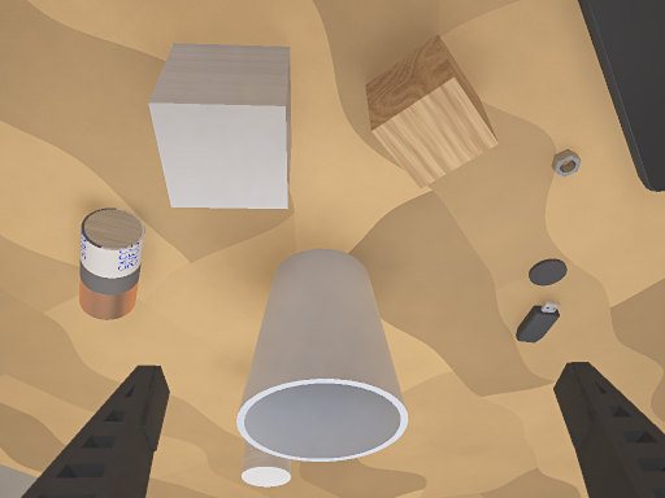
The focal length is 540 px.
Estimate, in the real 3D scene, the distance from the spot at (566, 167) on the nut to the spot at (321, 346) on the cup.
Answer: My estimate is 12.8 cm.
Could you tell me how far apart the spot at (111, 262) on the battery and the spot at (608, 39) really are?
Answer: That's roughly 20.9 cm.
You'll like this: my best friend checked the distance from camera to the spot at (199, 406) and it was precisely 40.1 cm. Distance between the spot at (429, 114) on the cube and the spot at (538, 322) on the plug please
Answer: Straight line: 18.4 cm.
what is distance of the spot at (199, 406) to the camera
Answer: That's given as 40.1 cm.
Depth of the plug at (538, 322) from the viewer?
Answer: The camera is 32.5 cm from the plug at (538, 322).
